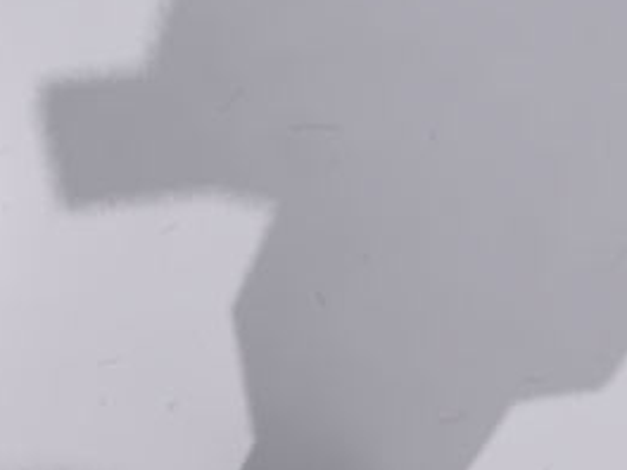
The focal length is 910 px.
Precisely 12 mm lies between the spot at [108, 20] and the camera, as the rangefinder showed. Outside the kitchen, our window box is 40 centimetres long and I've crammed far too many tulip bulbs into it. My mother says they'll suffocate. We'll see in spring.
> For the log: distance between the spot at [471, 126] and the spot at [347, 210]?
2.2 centimetres
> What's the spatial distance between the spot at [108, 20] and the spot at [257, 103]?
2.3 centimetres
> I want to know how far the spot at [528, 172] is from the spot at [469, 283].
2 centimetres
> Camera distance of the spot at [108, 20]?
I think there's been a mix-up: it looks like 11.9 centimetres, not 12 mm.
